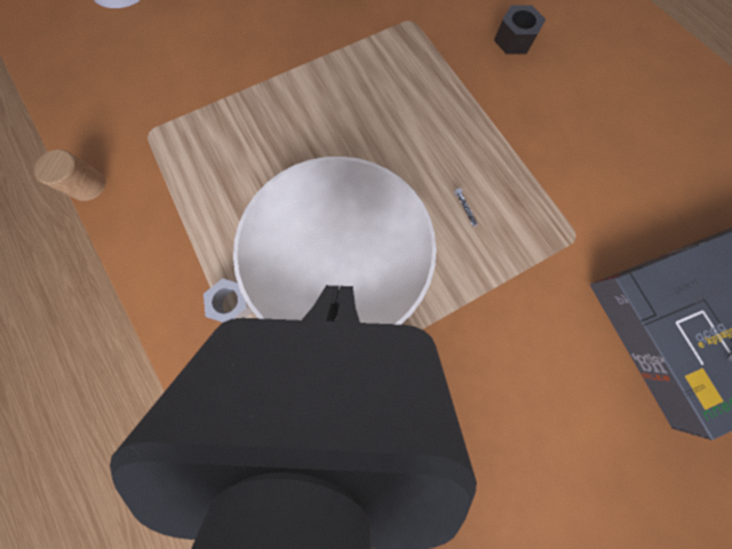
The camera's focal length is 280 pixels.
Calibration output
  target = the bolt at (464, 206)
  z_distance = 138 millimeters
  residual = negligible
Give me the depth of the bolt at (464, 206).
I'll go with the given 138 millimeters.

